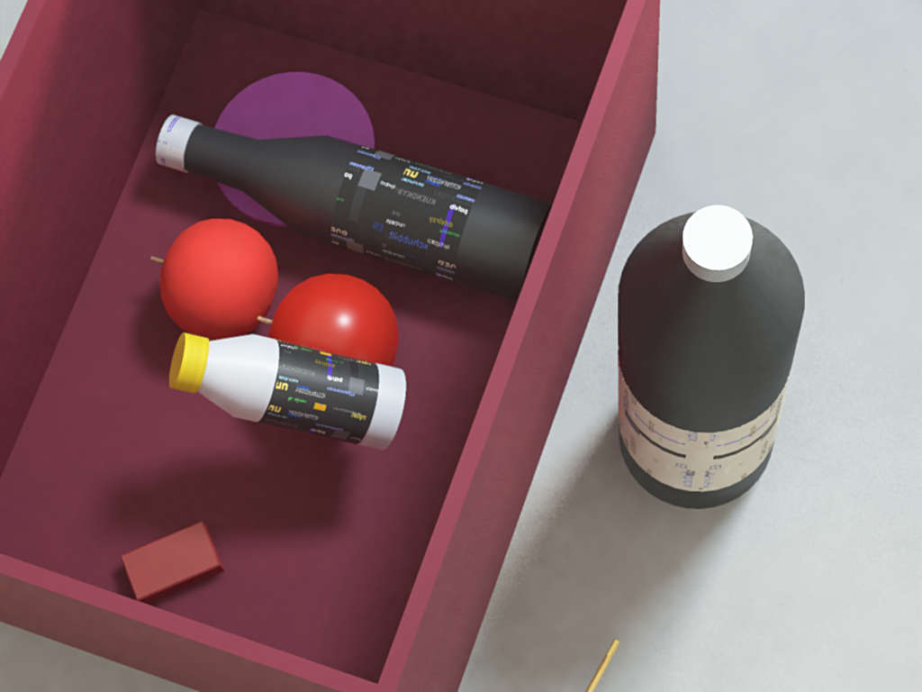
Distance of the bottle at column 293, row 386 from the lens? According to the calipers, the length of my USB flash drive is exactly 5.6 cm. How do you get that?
Real size ~ 12.5 cm
Edges: (172, 359), (402, 412)
Apparent size = sqrt((402 - 172)**2 + (412 - 359)**2) = 236 px
Focal length ~ 2230 px
Distance = focal length * real size / apparent size = 2230 * 12.5 / 236 = 118.1 cm
